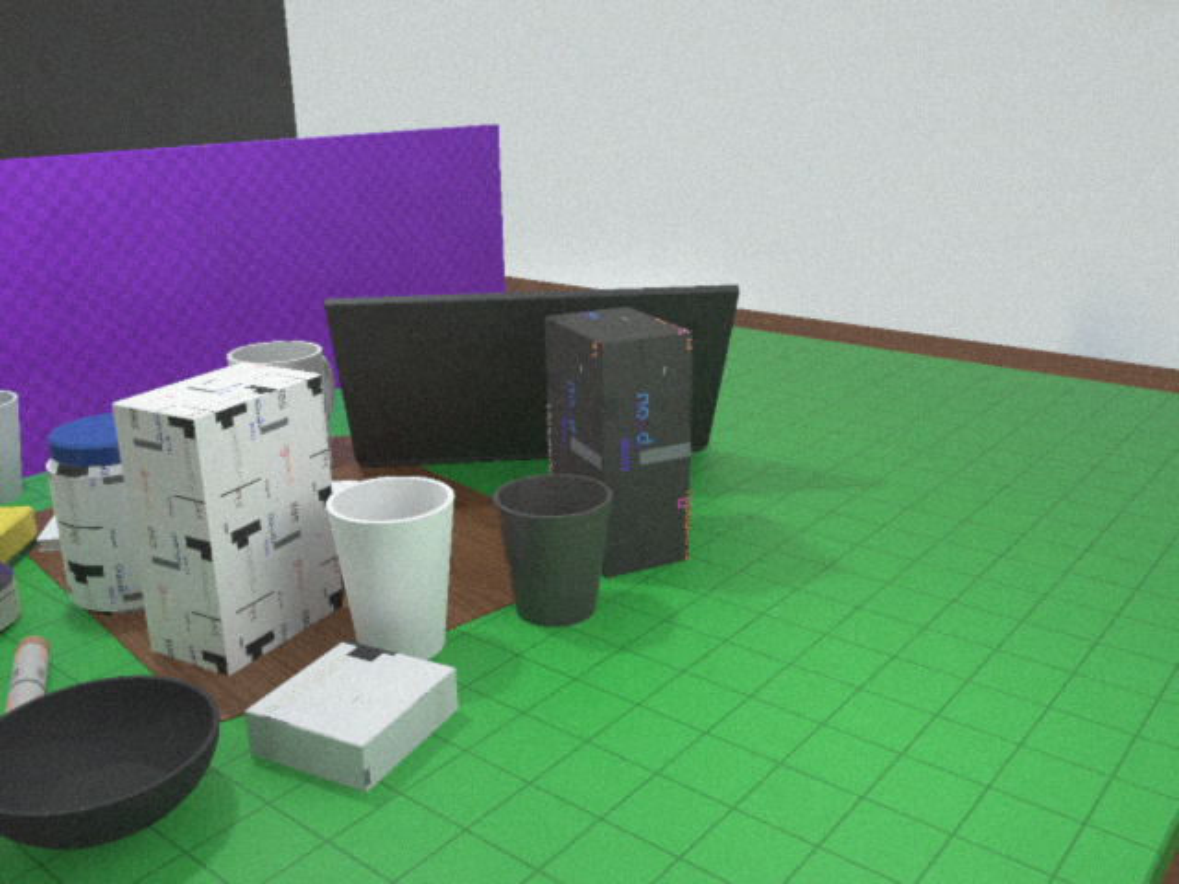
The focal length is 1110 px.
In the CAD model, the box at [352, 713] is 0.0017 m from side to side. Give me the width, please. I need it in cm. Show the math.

0.0017 m can't be right, so I'll go by the picture.
Distance from the camera ≈ 59.7 cm
Edges: (271, 693), (428, 734)
Size in the image = √((428 − 271)² + (734 − 693)²) = 162 px
Real size = distance from the camera × size in the image ÷ focal length = 59.7 × 162 ÷ 1110 = 8.7 cm
